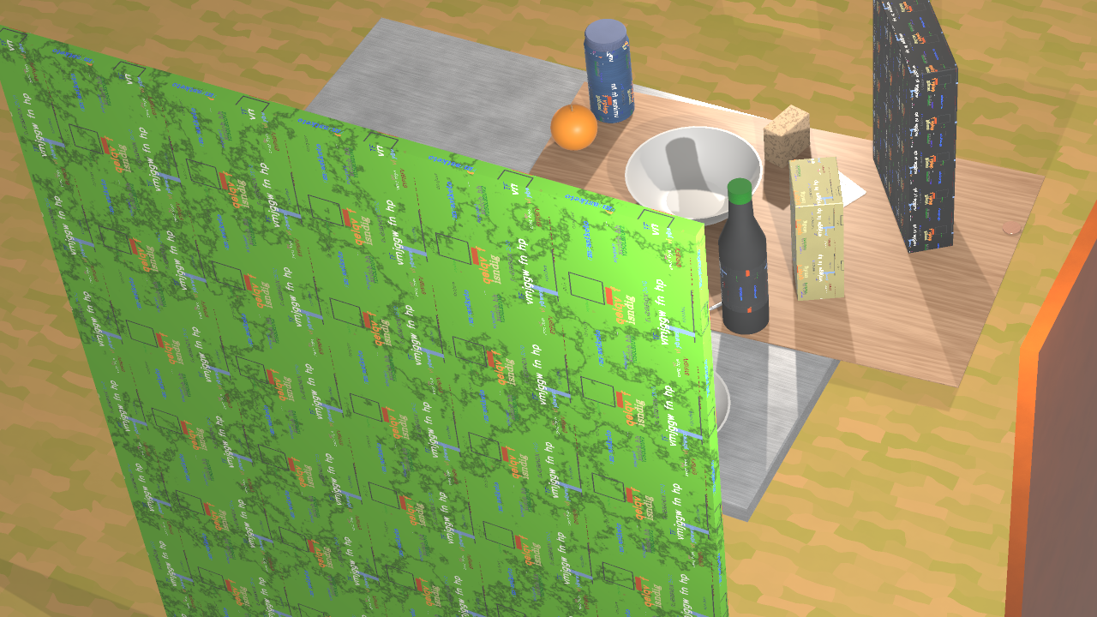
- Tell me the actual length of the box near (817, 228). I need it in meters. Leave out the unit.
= 0.19
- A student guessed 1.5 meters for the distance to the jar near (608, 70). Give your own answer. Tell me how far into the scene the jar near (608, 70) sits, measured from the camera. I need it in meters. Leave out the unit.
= 3.56
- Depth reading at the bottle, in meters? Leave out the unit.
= 3.24
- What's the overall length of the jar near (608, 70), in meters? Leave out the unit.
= 0.15
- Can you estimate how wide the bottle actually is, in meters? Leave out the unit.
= 0.06
